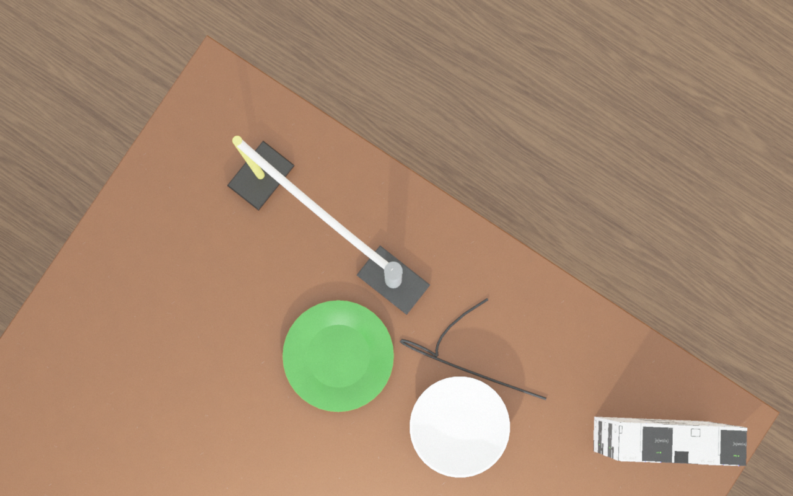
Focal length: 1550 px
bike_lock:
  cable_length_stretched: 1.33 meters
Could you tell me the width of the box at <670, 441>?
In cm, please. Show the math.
Depth ≈ 230.1 cm
Opposite edges: (669, 462), (671, 420)
Apparent span = √((671 - 669)² + (462 - 420)²) = 42 px
Real span = depth × apparent span / focal length = 230.1 × 42 / 1550 = 6.2 cm
